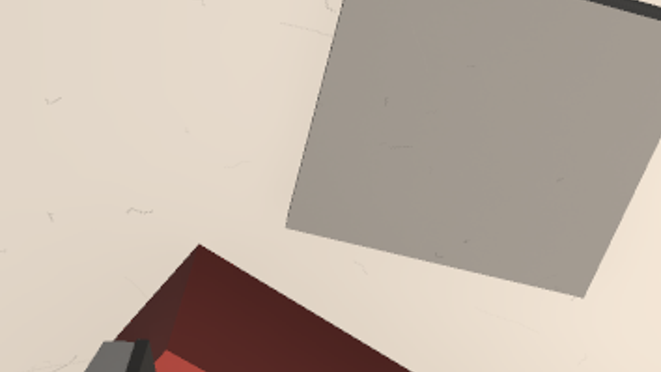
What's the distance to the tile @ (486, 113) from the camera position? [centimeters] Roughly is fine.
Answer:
21 centimeters.
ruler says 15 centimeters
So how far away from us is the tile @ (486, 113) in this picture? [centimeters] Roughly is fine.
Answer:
15 centimeters.
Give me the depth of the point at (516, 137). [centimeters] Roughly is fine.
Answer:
15 centimeters.
